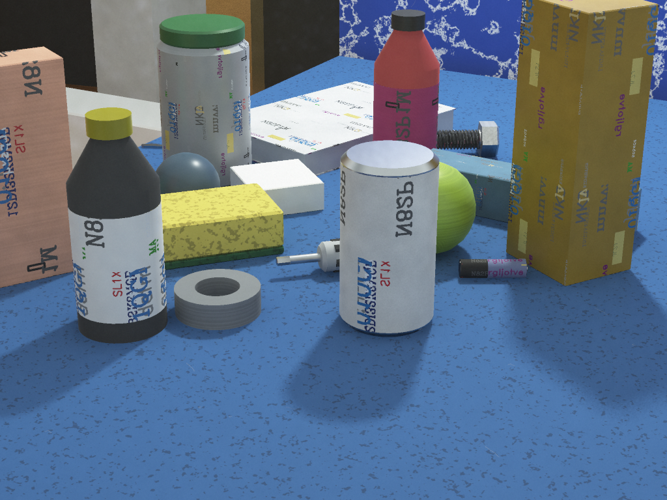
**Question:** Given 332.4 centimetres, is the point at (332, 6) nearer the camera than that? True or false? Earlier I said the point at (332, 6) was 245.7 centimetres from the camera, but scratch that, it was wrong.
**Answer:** False

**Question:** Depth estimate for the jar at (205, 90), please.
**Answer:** That's 105.3 centimetres.

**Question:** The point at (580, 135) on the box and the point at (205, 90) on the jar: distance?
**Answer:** About 34.6 centimetres.

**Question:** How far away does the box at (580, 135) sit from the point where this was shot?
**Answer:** 86.5 centimetres or so.

